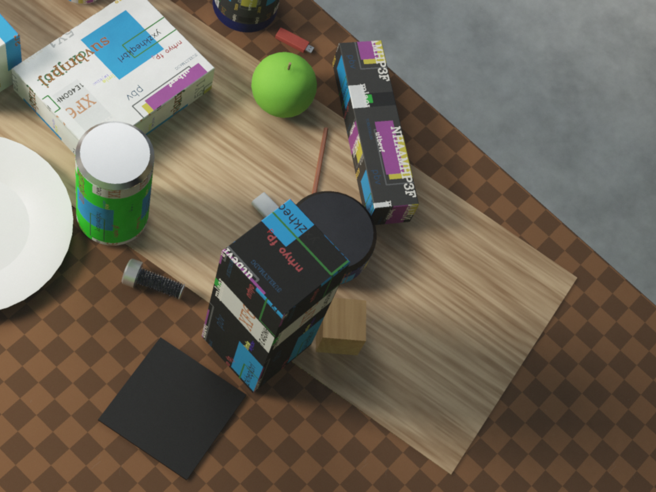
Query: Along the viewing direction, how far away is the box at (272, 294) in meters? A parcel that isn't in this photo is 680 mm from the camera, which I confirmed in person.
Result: 0.958 metres
